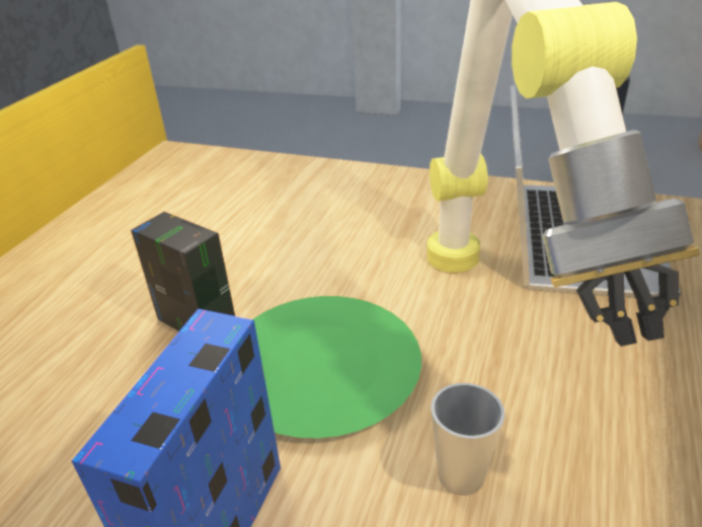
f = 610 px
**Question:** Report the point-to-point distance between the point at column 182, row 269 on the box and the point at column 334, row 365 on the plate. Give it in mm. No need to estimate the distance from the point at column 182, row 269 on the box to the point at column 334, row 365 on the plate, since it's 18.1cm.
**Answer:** I'll go with the given 181 mm.

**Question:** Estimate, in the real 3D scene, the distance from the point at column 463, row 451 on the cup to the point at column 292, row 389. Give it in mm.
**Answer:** It comes to 200 mm.

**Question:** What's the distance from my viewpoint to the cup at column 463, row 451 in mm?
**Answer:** 454 mm.

